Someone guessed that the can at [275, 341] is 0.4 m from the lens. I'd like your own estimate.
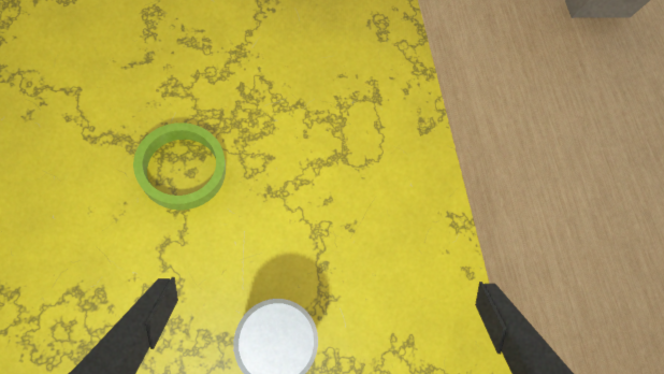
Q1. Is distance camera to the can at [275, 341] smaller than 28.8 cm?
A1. no

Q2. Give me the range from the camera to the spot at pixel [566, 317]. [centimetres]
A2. ~144.6 cm

